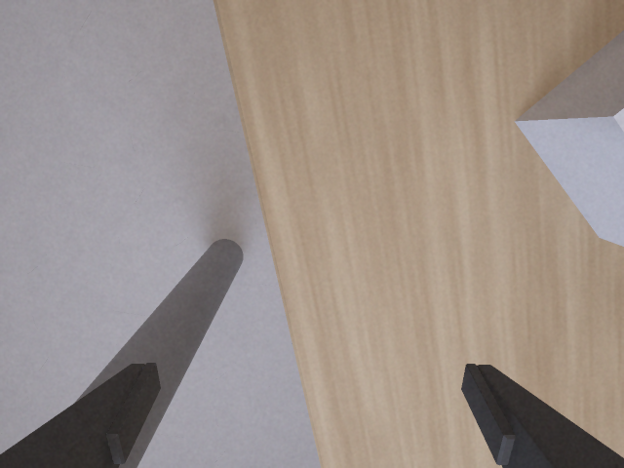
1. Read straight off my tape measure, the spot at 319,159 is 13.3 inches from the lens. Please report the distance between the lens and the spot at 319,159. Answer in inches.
You said it's 13.3 inches.
